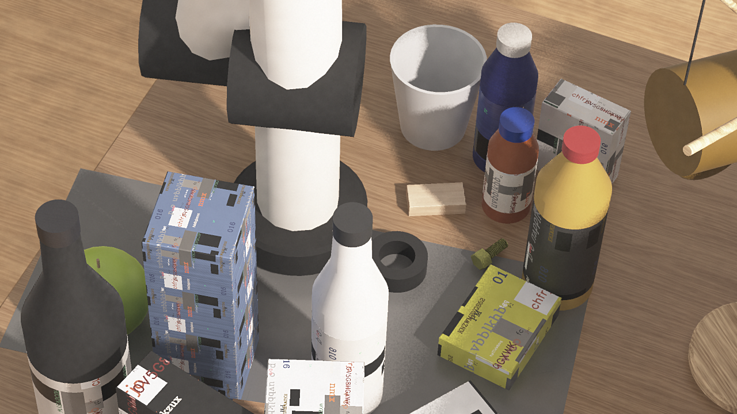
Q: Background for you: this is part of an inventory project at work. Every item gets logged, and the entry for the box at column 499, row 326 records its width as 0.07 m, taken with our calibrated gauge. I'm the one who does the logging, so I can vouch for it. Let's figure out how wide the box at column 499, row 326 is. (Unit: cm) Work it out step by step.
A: Actual size = 7.0 cm (given)
So the width is 7.0 cm.
